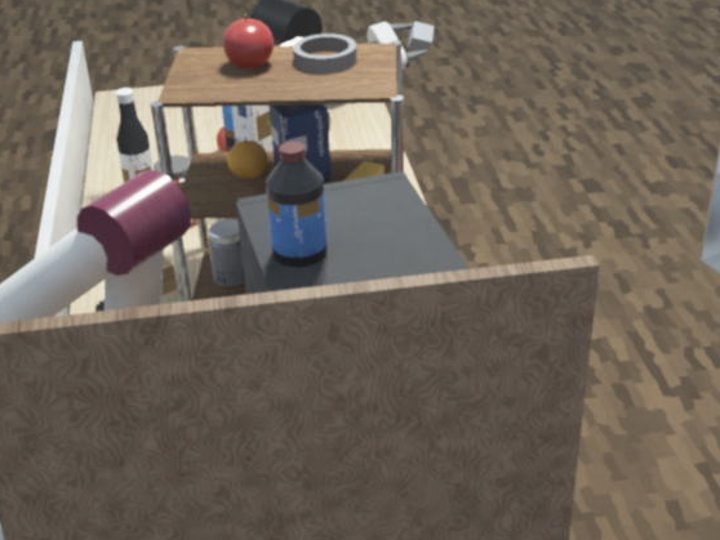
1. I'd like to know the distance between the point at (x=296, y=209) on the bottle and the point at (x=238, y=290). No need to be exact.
0.6 m
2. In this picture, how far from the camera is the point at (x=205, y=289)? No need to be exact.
1.8 m
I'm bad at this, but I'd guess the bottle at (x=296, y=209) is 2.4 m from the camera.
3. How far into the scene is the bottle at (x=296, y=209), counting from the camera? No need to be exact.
1.3 m
